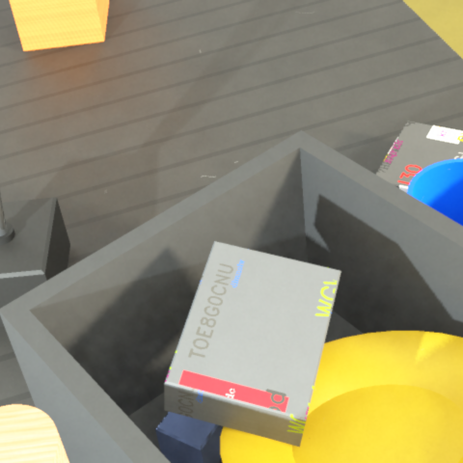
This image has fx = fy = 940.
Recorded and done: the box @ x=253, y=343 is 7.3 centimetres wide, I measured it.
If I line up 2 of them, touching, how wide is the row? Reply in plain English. That would be 14.6 centimetres.
